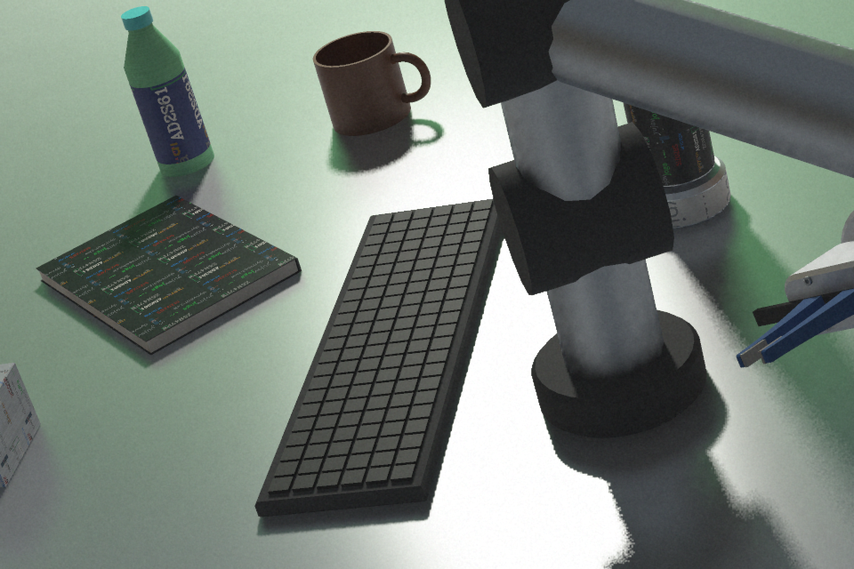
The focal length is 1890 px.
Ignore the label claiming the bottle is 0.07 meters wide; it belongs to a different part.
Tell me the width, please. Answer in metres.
0.06 meters.
